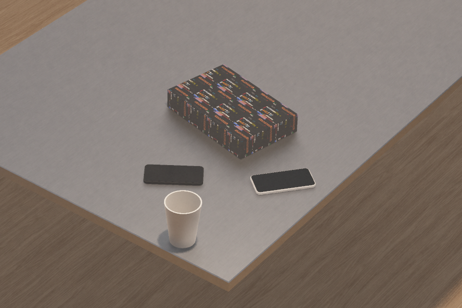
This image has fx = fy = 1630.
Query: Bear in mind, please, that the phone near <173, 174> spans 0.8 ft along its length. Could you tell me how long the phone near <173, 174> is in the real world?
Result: The stated value is 0.8 ft.
